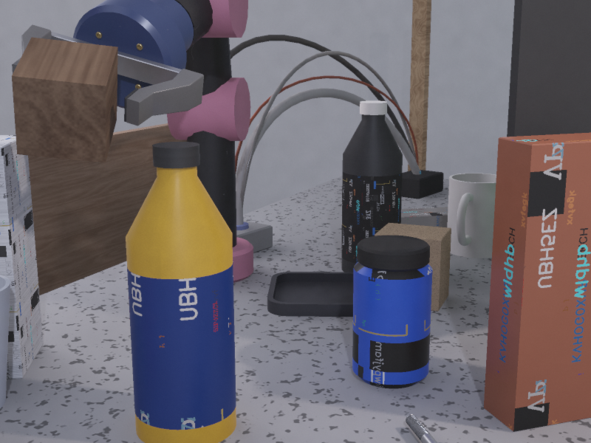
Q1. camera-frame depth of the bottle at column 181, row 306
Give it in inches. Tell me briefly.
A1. Roughly 19.9 inches from the viewpoint.

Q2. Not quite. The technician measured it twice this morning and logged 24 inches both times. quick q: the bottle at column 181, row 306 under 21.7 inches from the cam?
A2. No.

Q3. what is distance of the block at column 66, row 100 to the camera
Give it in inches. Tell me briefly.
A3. It's 24.9 inches away.

